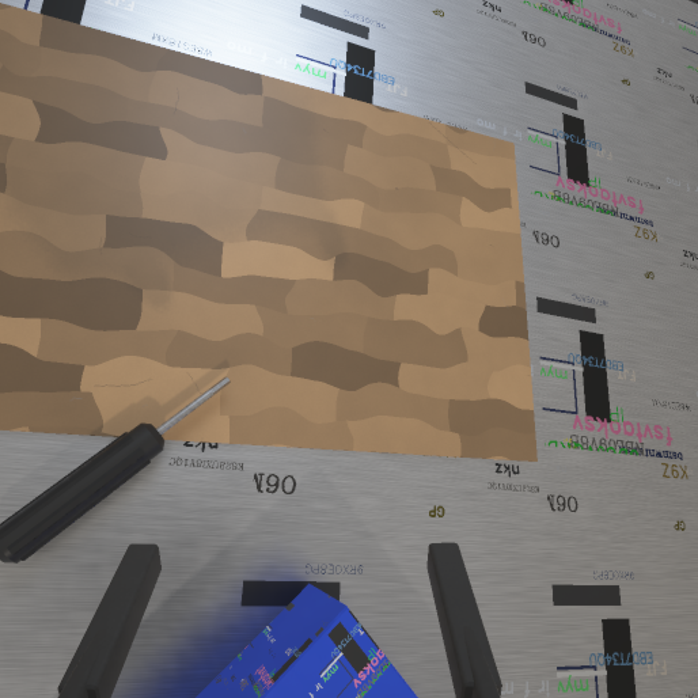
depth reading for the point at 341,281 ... 29 cm.
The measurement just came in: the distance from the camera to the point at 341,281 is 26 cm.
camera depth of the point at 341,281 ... 26 cm.
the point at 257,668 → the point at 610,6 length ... 48 cm.
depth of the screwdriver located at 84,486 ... 19 cm.
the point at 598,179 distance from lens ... 34 cm.
